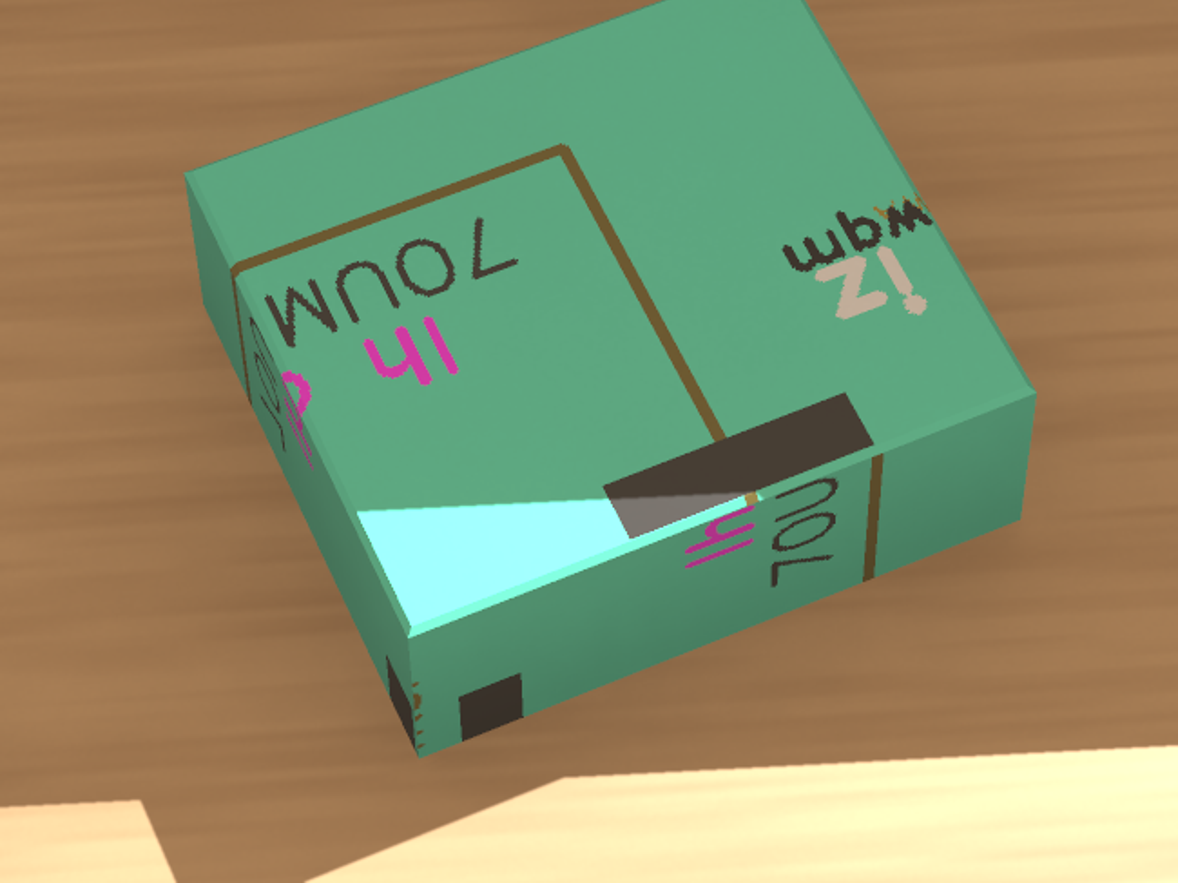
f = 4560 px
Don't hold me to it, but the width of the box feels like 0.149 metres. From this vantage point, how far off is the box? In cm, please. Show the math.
True size ~ 8.1 cm
Endpoints: (284, 472), (930, 215)
Apparent size = sqrt((930 - 284)**2 + (472 - 215)**2) = 695 px
Distance = focal length * true size / apparent size = 4560 * 8.1 / 695 = 53.1 cm
